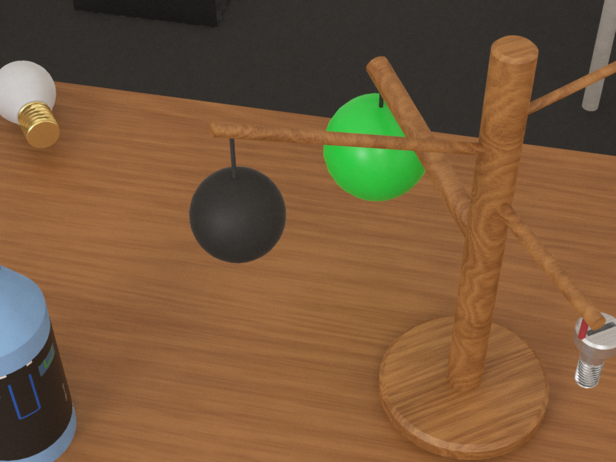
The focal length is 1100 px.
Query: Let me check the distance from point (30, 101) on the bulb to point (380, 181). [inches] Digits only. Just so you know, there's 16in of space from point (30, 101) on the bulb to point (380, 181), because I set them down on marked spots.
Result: 16
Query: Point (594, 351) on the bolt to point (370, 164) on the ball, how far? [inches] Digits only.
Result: 10.4
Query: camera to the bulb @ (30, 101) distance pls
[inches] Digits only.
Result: 43.1
